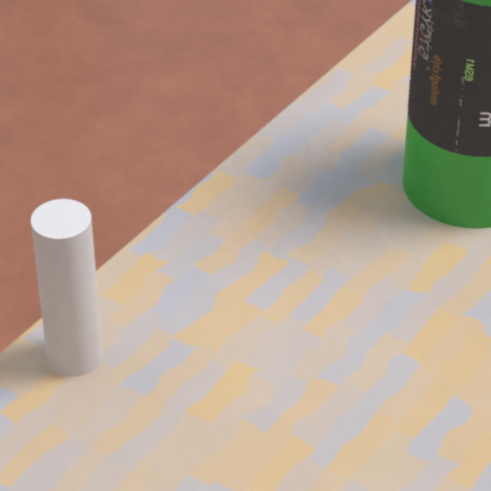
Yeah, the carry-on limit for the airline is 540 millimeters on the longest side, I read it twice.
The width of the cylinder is 21 millimeters.
